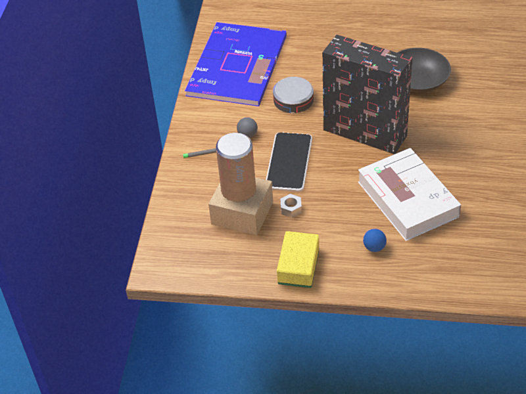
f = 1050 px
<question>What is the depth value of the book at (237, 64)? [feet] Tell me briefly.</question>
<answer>About 7.5 ft from the camera.</answer>
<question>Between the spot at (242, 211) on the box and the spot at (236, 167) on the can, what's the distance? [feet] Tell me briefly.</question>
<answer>Roughly 0.3 ft.</answer>
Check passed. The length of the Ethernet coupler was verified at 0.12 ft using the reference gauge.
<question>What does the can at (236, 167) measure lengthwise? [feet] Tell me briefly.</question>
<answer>Probably 0.4 ft.</answer>
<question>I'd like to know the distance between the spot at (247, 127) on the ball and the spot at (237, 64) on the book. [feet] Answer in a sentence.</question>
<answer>That's roughly 0.7 ft.</answer>
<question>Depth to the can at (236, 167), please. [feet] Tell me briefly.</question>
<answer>6.1 ft from the camera.</answer>
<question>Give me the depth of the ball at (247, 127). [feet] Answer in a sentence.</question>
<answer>I'd estimate 6.9 ft.</answer>
